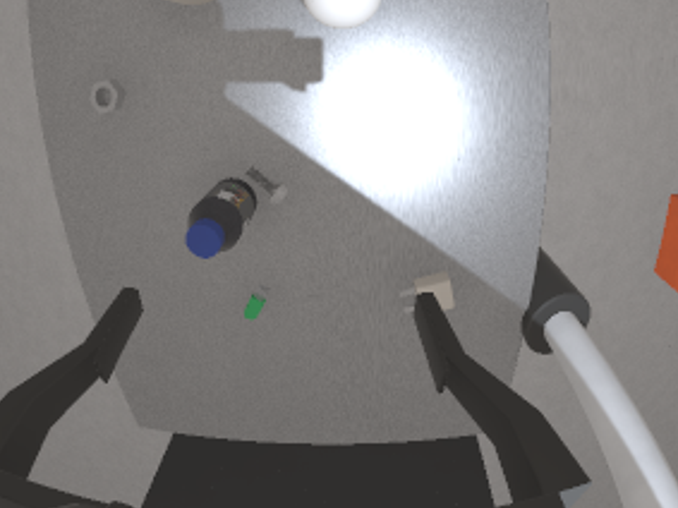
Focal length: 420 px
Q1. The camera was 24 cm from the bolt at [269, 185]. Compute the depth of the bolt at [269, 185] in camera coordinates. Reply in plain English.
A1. The camera is 24 cm from the bolt at [269, 185].

